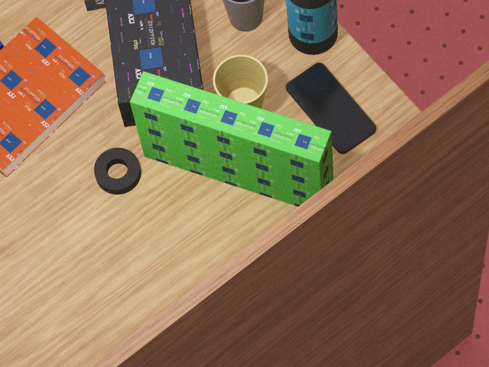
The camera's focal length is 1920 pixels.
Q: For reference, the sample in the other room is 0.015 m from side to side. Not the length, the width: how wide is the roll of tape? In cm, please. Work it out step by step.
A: Distance from the camera ≈ 284.5 cm
Edge pixels: (95, 176), (139, 165)
Size in pixels = sqrt((139 - 95)^2 + (176 - 165)^2) = 45 px
Physical size = distance from the camera * size in pixels / focal length = 284.5 * 45 / 1920 = 6.7 cm
